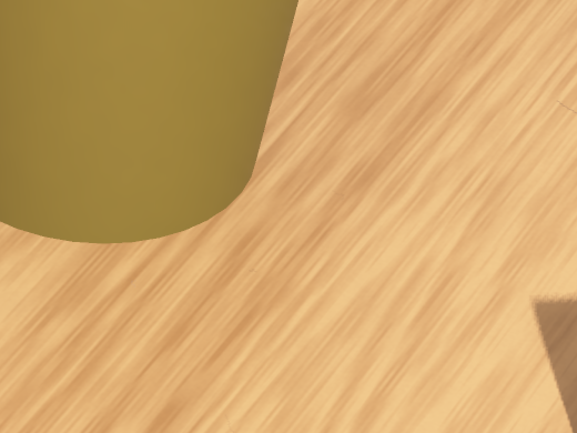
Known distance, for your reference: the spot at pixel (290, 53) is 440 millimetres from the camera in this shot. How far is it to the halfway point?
220 millimetres.
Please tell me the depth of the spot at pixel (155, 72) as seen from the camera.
389 millimetres.
